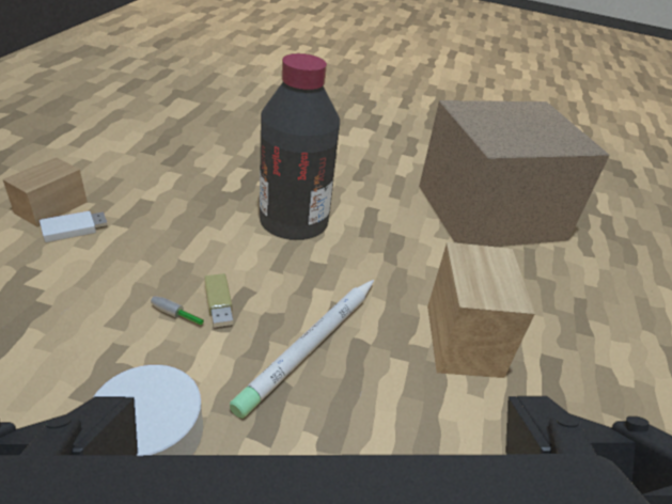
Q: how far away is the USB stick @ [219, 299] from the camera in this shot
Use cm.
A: About 35.7 cm.
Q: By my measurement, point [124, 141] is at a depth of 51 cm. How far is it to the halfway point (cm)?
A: 25.5 cm.
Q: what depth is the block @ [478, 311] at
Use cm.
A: About 29.9 cm.
